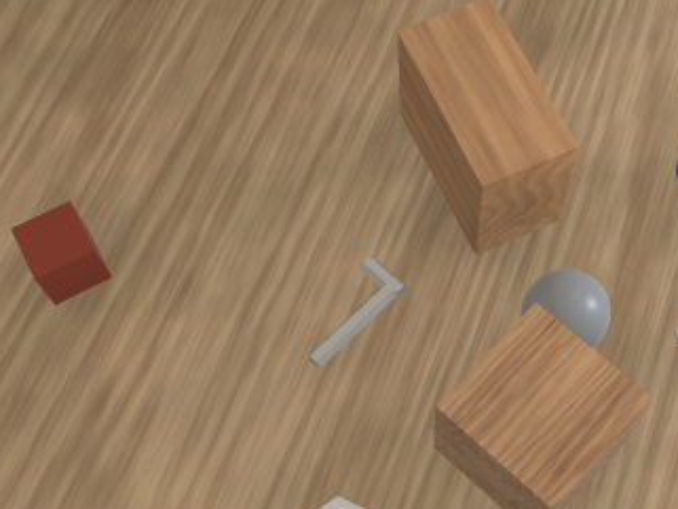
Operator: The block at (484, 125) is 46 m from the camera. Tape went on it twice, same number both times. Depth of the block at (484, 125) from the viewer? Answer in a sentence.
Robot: 46 m can't be right. It looks like about 46.5 centimeters.
